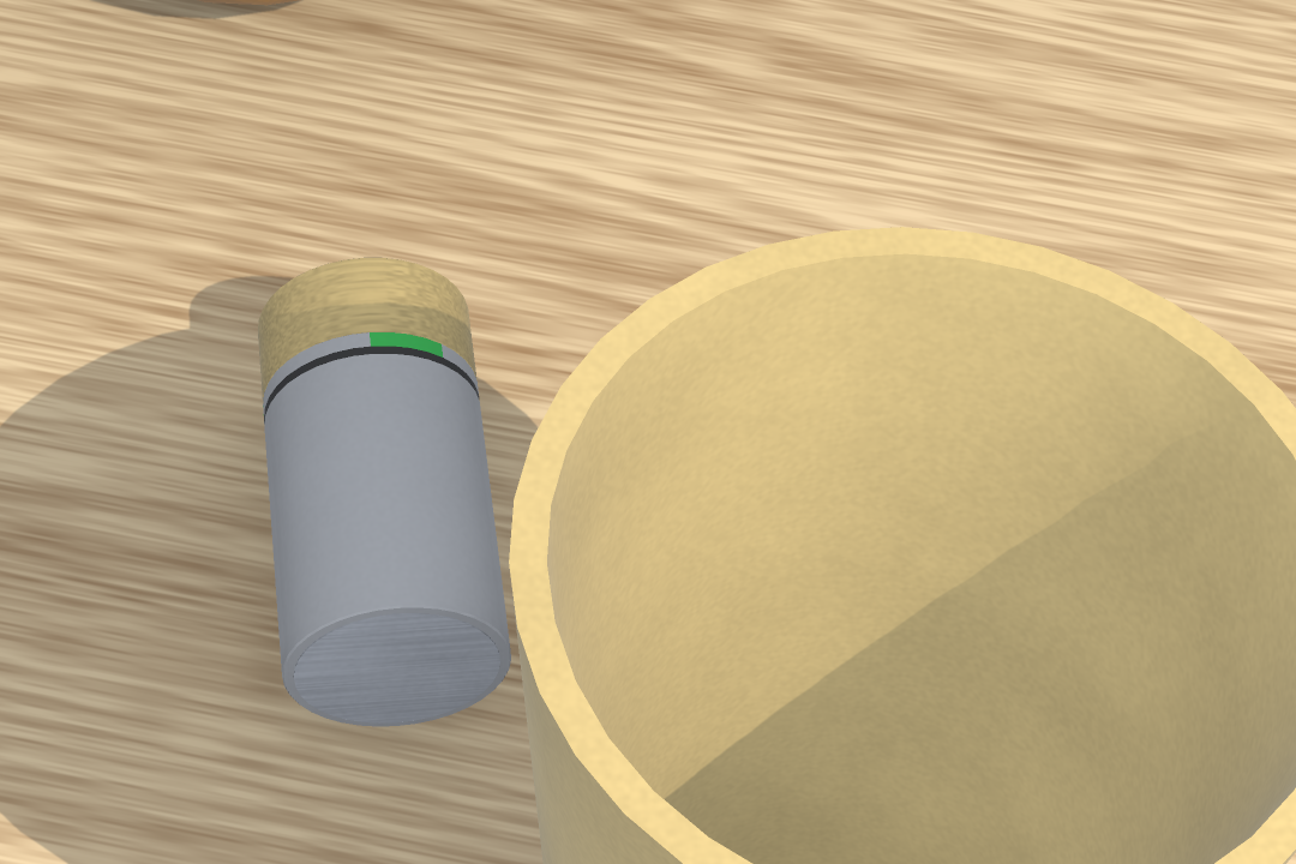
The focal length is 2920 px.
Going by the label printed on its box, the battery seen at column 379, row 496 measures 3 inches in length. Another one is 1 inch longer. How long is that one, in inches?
4 inches.
